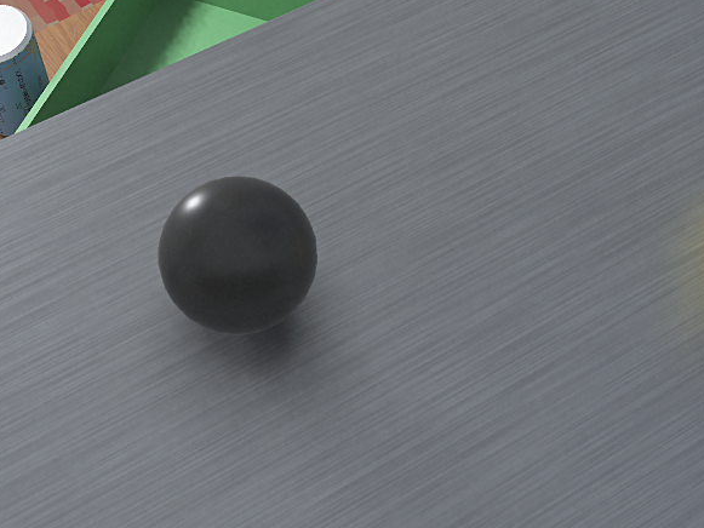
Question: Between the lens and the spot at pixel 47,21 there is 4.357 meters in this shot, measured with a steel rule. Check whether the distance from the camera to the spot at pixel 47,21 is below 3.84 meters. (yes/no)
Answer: no

